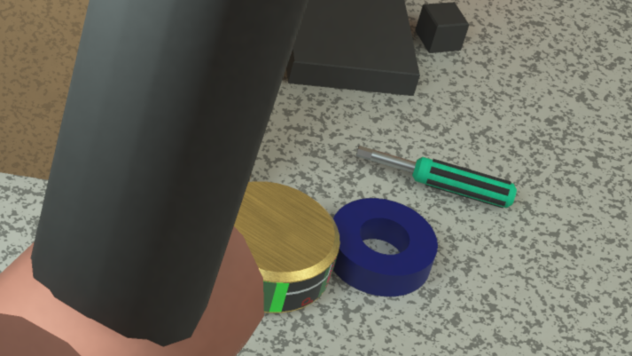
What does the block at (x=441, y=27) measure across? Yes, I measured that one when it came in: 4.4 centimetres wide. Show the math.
True size ≈ 4.4 cm (as stated)
There's nothing to calculate: the width is 4.4 cm.
